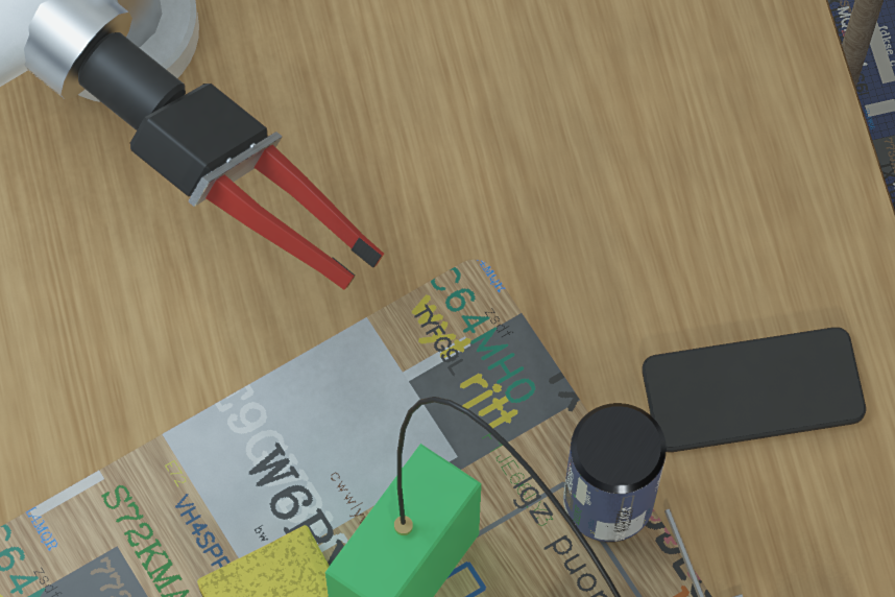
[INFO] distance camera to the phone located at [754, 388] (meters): 2.05
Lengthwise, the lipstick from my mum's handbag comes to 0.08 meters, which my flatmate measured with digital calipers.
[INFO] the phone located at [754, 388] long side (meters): 0.16
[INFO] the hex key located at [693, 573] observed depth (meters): 2.02
